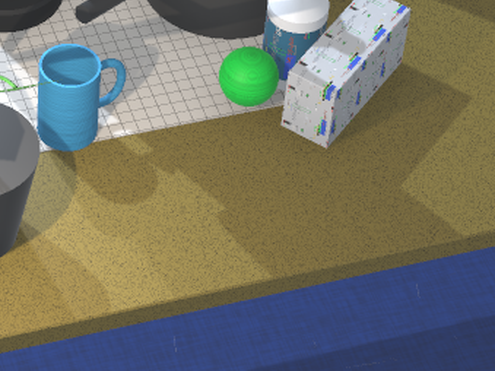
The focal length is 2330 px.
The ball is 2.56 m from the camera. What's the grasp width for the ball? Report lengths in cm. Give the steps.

Distance = 256.0 cm (your figure)
Opposite edges: (219, 76), (278, 76)
Size in pixels = 278 - 219 = 59 px
Real size = distance * size in pixels / focal length = 256.0 * 59 / 2330 = 6.5 cm
